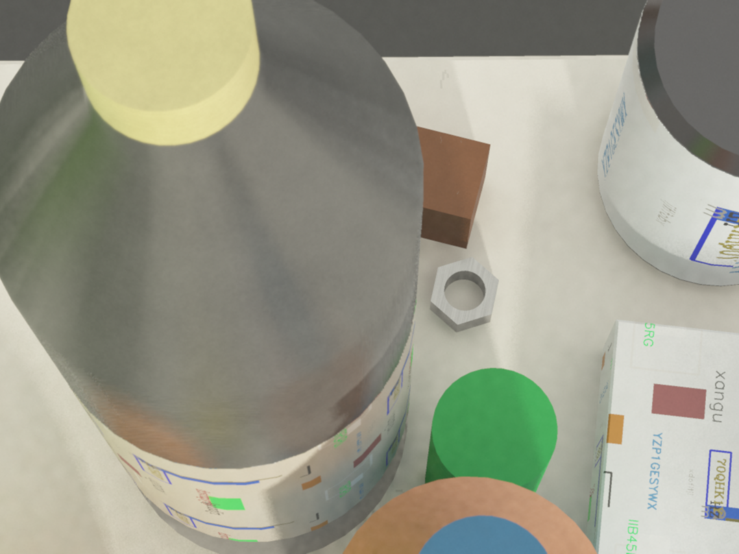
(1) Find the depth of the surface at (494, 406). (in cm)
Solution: 53.7 centimetres
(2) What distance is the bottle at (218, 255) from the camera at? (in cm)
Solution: 36 centimetres
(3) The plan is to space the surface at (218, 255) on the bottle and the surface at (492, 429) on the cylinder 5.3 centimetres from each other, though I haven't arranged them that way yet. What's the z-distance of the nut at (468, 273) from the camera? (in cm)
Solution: 62.8 centimetres
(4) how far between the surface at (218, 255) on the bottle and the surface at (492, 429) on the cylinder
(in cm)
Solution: 19.1 centimetres
